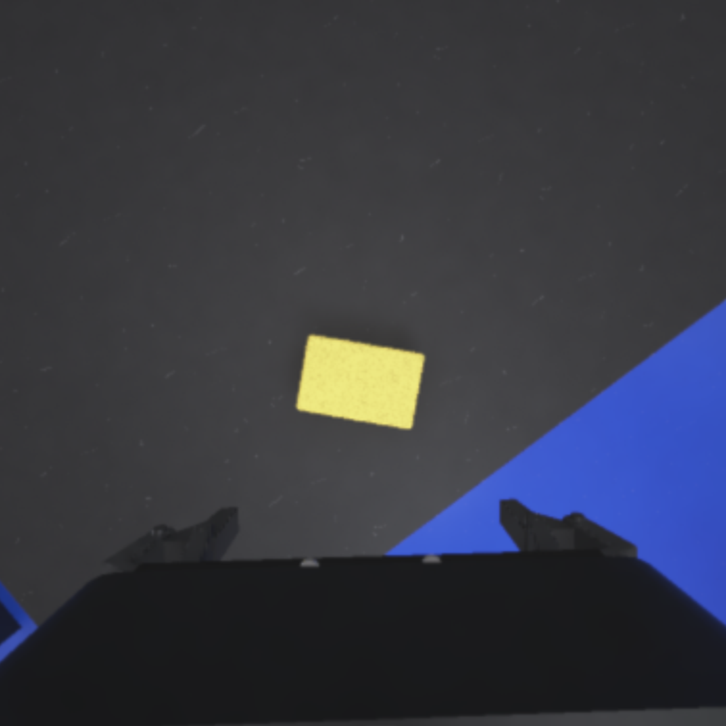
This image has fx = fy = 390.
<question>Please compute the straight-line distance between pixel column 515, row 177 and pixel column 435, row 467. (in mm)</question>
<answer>302</answer>
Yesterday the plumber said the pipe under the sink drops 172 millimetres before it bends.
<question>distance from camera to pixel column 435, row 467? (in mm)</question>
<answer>404</answer>
